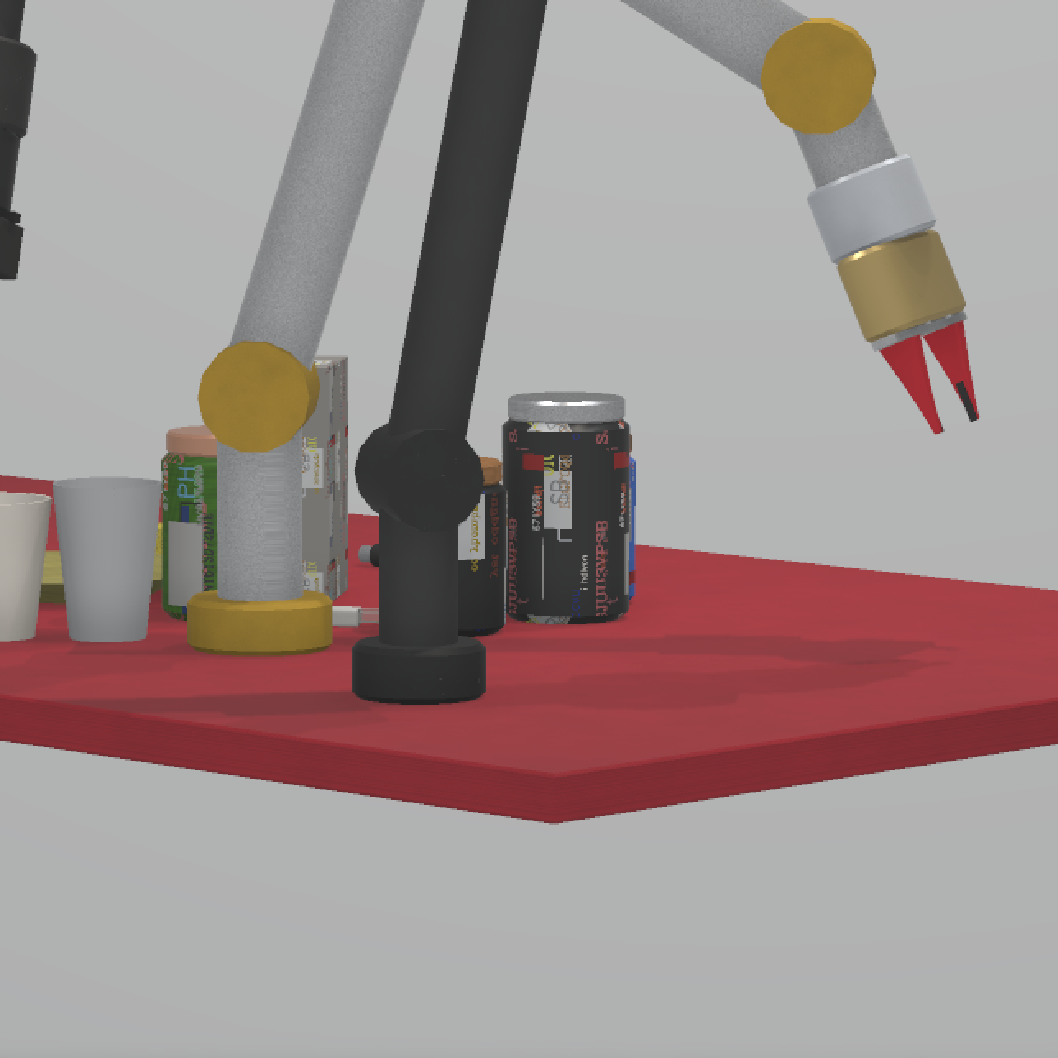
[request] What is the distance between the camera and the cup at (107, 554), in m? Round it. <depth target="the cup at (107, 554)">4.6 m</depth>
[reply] According to the information above, 4.6 m.
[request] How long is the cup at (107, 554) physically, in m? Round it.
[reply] 0.1 m.
